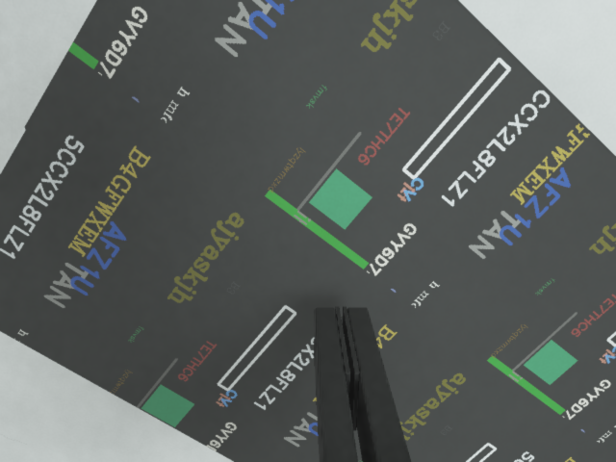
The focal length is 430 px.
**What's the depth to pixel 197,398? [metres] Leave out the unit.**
0.133

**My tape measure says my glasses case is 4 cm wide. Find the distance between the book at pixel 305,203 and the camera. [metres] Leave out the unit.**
0.113

